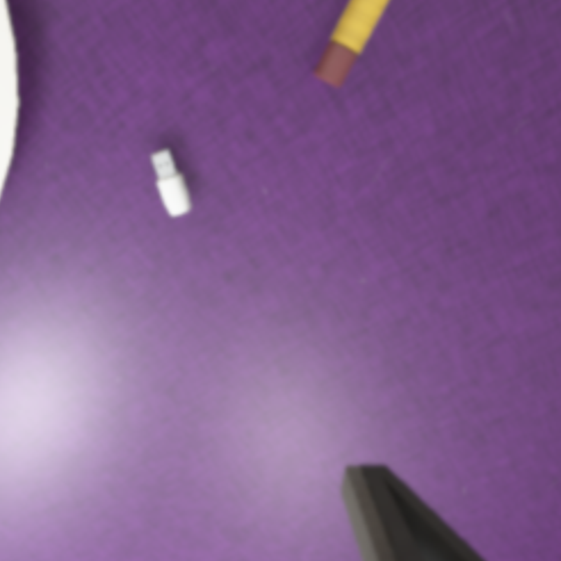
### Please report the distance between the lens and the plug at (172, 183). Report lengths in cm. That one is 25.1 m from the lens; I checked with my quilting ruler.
That 25.1 m doesn't fit this picture. I'd estimate 25.1cm.

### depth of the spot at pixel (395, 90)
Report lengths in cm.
26.5cm

